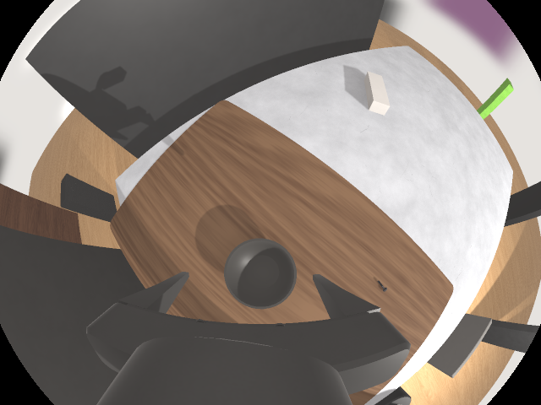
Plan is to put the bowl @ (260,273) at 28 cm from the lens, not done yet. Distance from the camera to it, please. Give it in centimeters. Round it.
24
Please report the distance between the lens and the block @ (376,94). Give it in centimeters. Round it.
29
